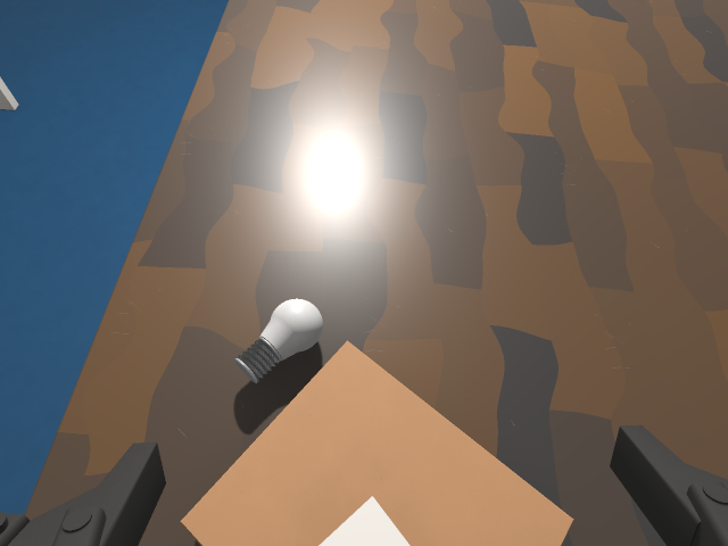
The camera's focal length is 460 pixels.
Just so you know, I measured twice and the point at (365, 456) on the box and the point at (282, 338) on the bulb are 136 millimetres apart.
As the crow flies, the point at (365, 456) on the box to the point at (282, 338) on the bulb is 136 millimetres.
